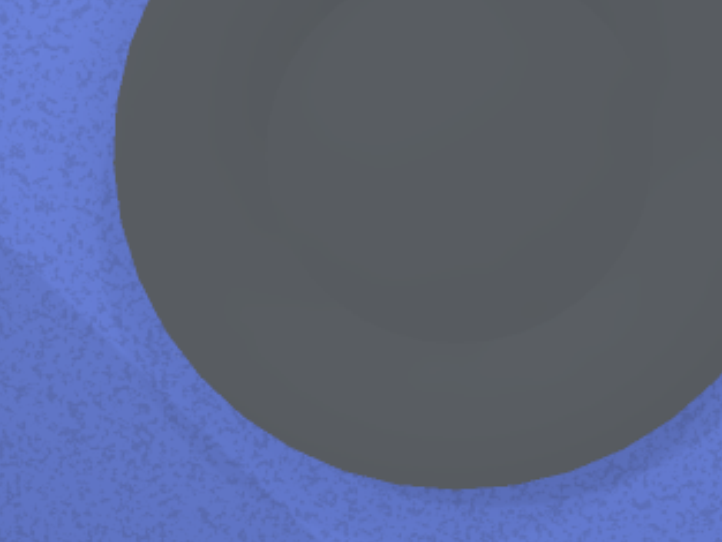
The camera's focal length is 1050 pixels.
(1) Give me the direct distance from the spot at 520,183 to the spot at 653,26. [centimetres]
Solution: ~6.3 centimeters.
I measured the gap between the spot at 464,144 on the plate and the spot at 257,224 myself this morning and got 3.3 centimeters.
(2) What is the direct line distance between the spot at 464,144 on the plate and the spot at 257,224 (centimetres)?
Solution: 3.3 centimeters.
